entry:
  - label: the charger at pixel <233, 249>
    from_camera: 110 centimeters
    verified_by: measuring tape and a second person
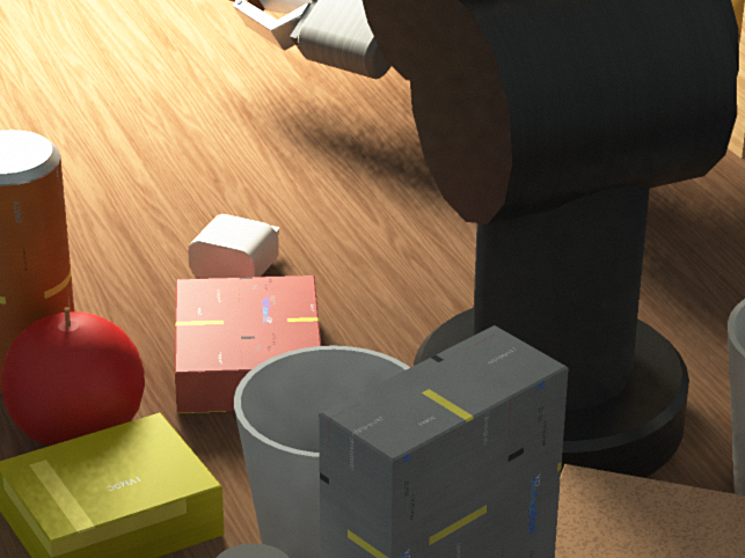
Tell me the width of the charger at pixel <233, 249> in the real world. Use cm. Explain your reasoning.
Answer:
Distance from the camera = 110.0 cm (as stated)
Edge pixels: (189, 246), (278, 246)
Span in pixels = 278 - 189 = 89 px
Focal length ≈ 2070 px
Real span = distance from the camera × span in pixels / focal length = 110.0 × 89 / 2070 = 4.7 cm
